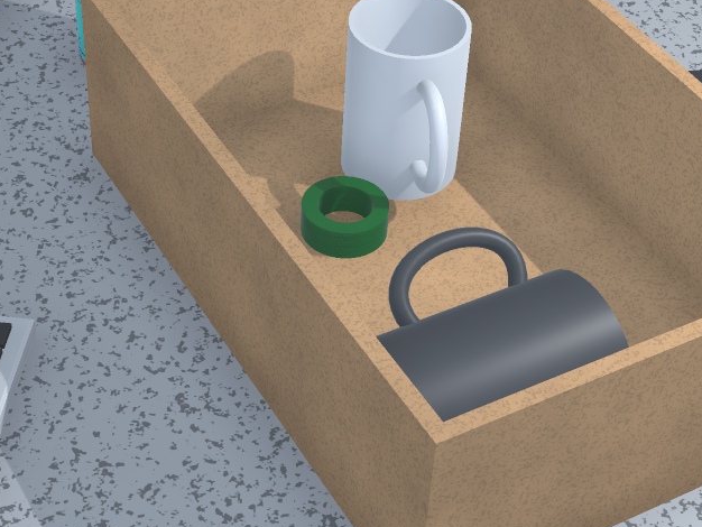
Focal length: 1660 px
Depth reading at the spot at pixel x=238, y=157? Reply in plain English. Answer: Relative to the camera, the spot at pixel x=238, y=157 sits at a depth of 1003 mm.
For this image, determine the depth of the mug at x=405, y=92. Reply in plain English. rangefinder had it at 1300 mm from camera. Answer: The camera sees the mug at x=405, y=92 at a depth of 1300 mm.
